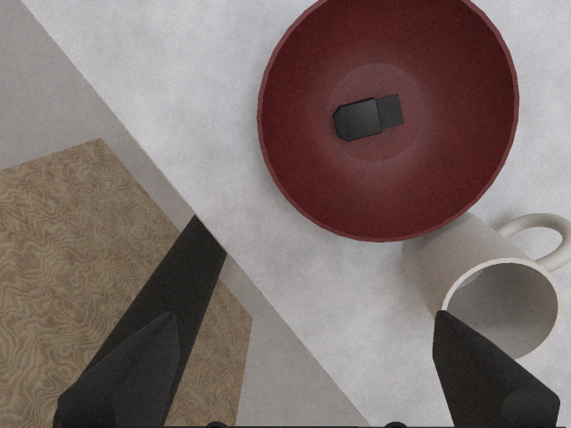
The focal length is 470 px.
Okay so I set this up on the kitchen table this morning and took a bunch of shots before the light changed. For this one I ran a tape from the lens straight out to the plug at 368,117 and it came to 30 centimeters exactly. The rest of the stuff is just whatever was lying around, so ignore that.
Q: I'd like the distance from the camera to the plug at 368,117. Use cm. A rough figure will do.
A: 30
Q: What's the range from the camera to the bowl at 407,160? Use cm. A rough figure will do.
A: 32
